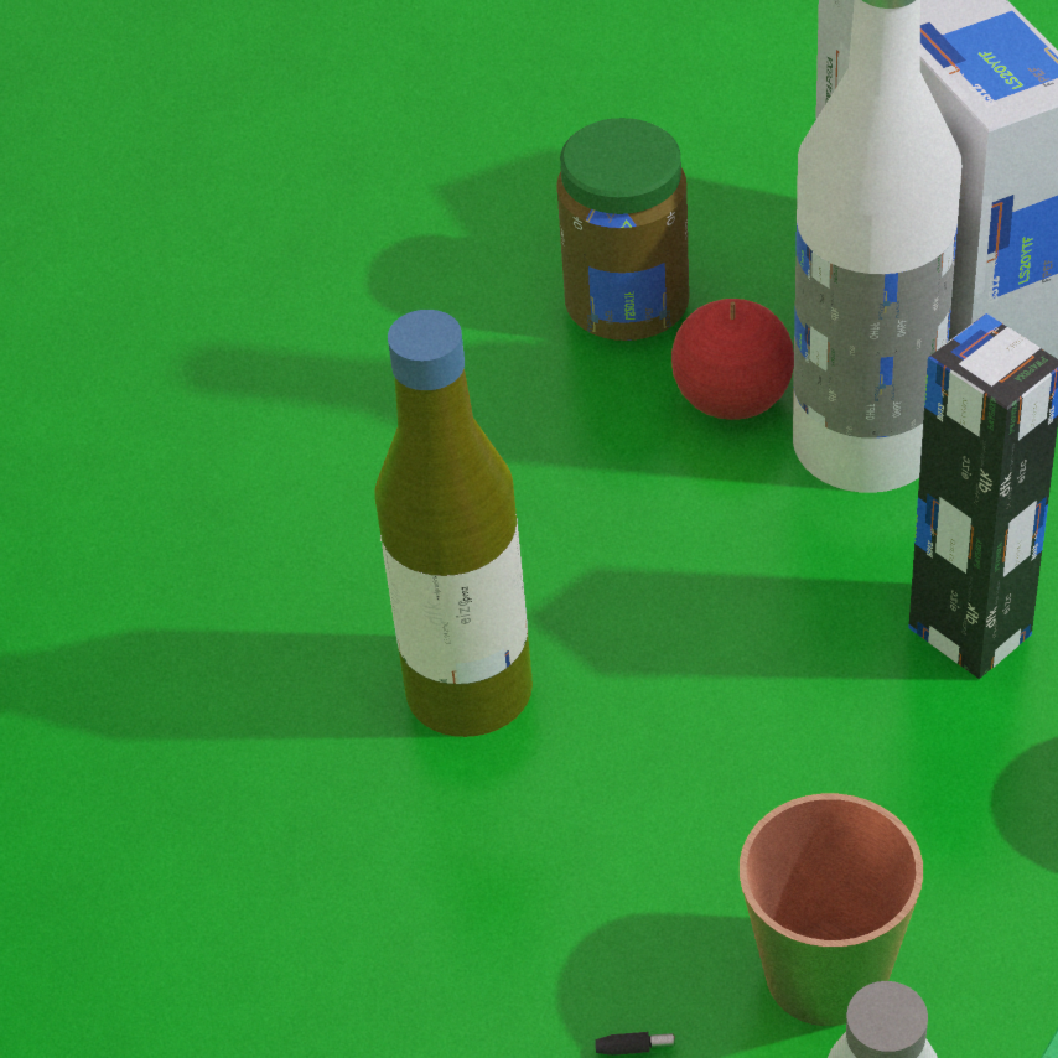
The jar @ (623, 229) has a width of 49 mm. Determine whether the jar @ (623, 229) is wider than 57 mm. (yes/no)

no

